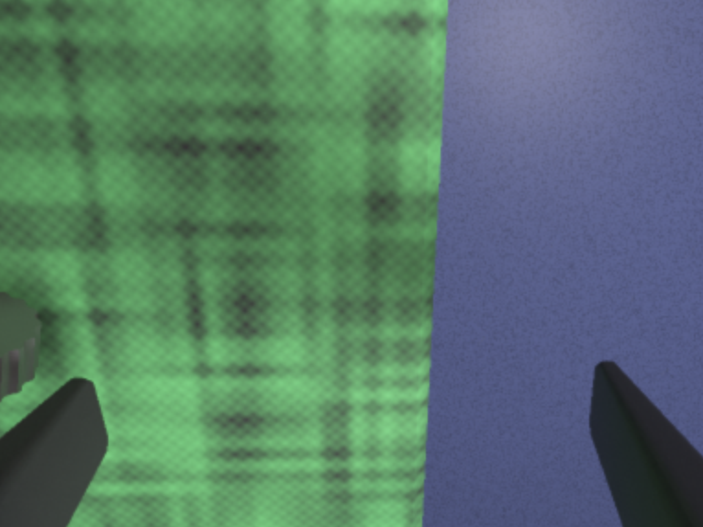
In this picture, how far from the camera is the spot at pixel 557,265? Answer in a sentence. It's 1.027 m away.
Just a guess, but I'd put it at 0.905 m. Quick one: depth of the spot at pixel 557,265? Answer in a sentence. The camera is 1.027 m from the spot at pixel 557,265.
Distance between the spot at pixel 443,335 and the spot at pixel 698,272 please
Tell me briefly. Close to 0.408 m.
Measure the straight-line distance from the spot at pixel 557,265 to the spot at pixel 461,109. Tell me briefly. 0.284 m or so.
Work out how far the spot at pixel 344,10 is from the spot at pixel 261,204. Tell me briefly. Around 0.03 m, point to point.
